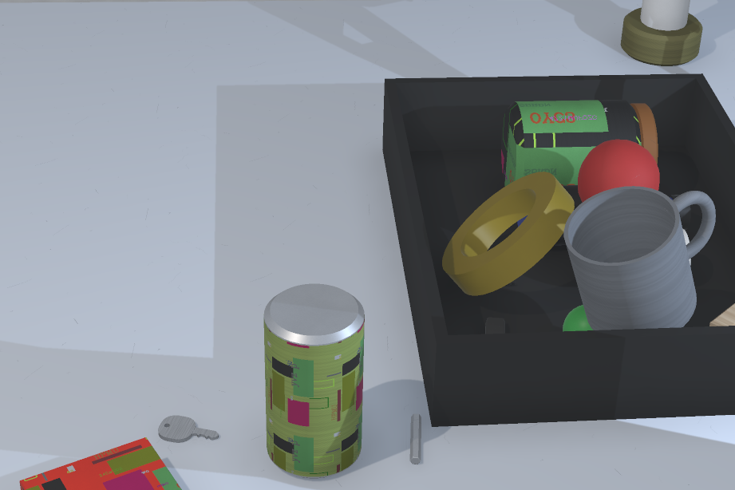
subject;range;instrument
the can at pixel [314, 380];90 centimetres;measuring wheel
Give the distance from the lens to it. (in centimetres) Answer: 90
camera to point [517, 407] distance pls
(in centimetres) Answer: 99.1
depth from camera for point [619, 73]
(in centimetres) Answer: 144.9
